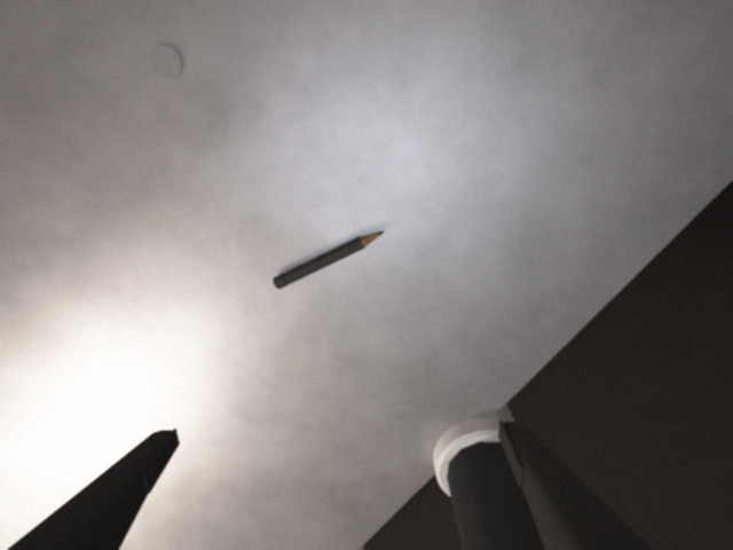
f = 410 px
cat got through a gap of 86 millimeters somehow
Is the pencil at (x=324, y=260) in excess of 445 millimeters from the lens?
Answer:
no
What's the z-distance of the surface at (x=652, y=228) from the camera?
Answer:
about 317 millimeters
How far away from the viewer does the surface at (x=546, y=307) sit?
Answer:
about 341 millimeters
